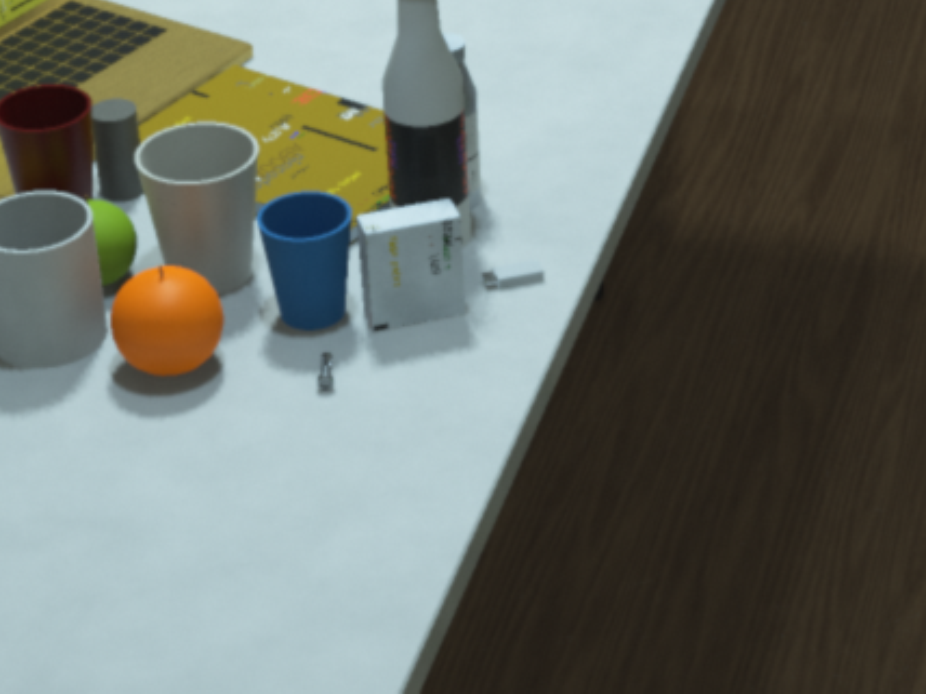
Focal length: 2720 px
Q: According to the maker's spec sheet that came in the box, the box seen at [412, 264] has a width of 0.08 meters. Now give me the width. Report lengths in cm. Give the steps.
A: Actual size ≈ 8.0 cm (as stated)
There's nothing to calculate: the width is 8.0 cm.
